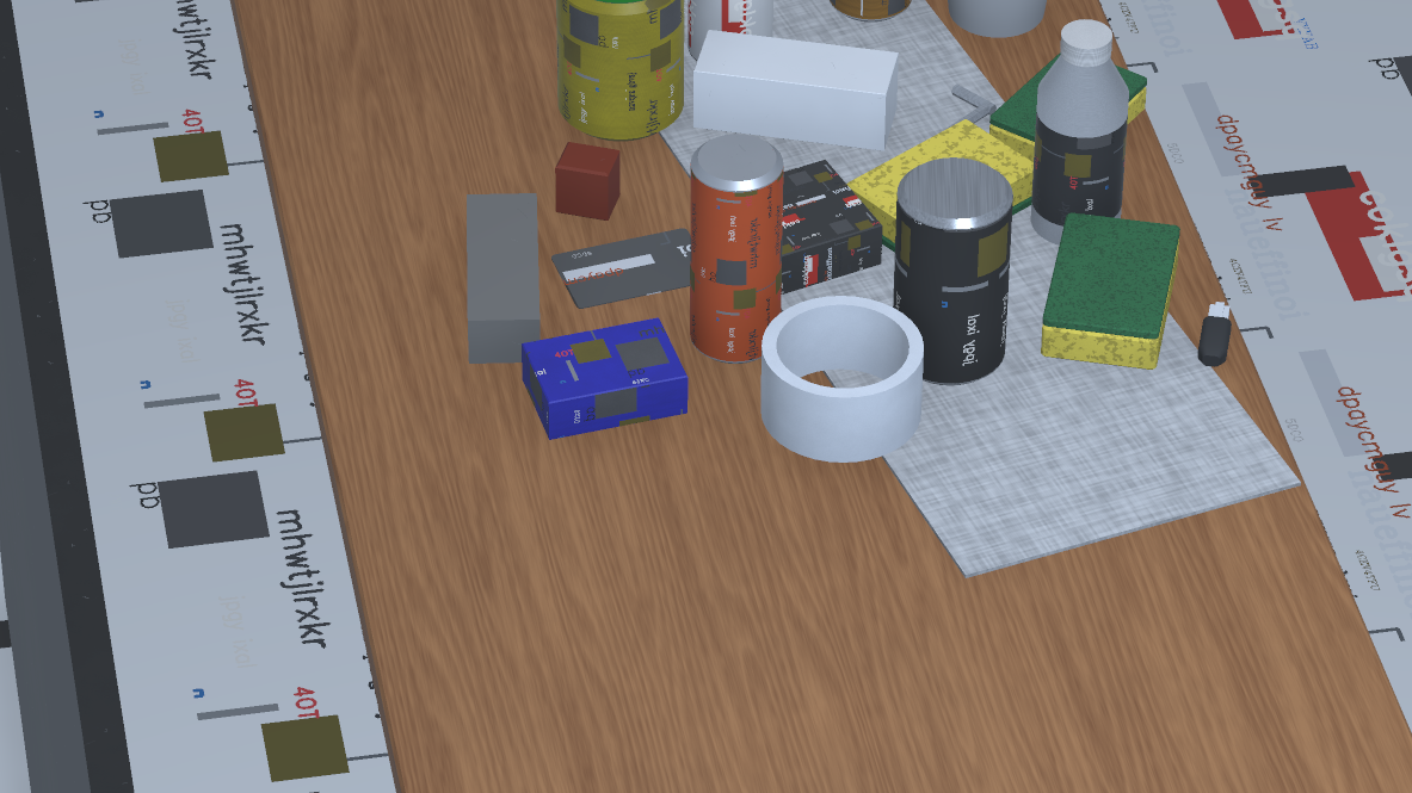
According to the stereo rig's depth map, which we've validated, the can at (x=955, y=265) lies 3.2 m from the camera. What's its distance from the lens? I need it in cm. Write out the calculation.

Depth ≈ 320.0 cm, as given
No estimate is needed, so the answer is 320.0 cm.
